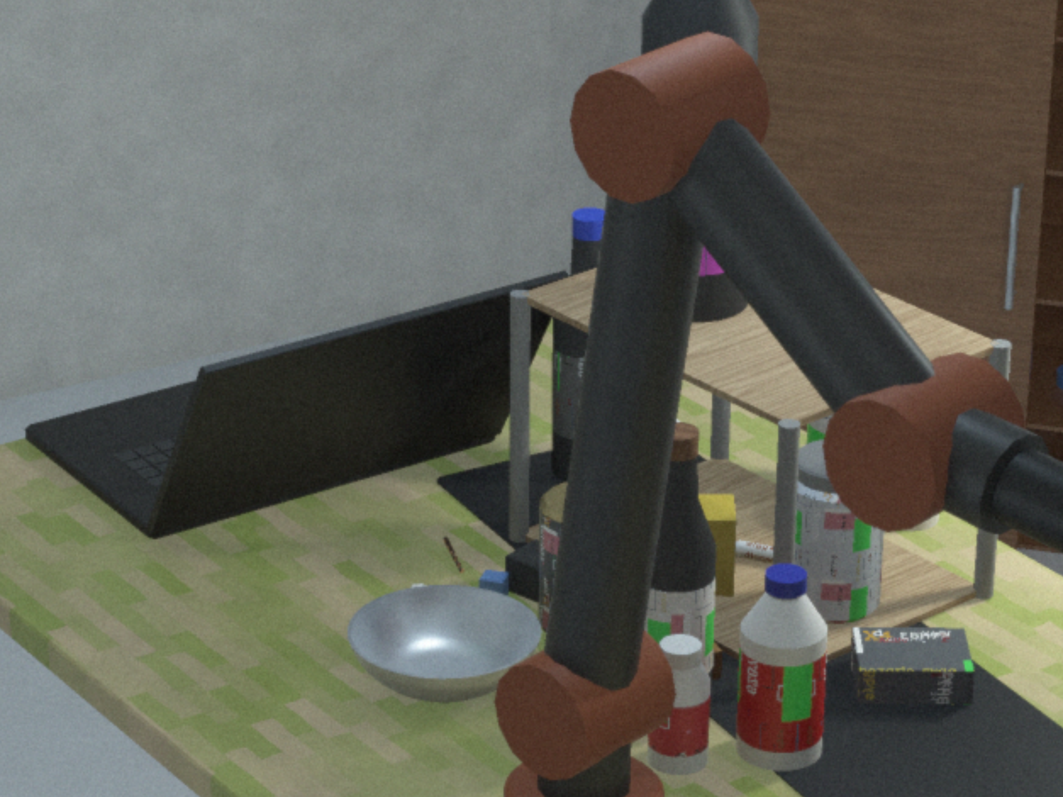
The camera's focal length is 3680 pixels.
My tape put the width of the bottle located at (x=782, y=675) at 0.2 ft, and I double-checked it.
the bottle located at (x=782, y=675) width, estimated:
0.2 ft.
